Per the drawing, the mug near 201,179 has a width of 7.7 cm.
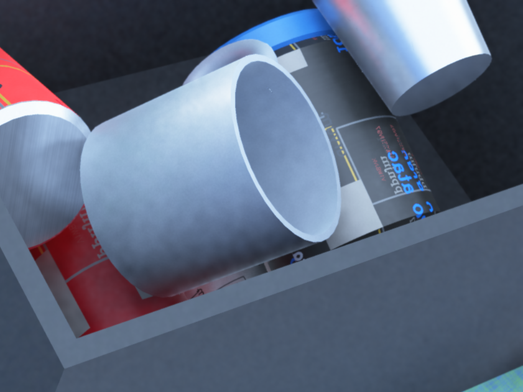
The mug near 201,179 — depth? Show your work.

True size ~ 7.7 cm (from the question)
Endpoints: (175, 89), (242, 270)
Apparent size = sqrt((242 - 175)**2 + (270 - 89)**2) = 193 px
Focal length ~ 1350 px
Depth = focal length * true size / apparent size = 1350 * 7.7 / 193 = 53.9 cm
